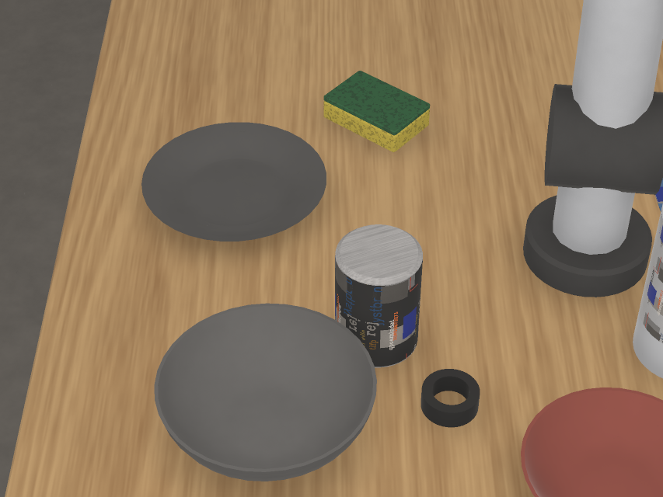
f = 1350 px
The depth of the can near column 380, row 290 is 1.12 m.
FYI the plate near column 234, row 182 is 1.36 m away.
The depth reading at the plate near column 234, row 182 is 1.36 m.
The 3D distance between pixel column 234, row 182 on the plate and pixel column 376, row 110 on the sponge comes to 0.17 m.
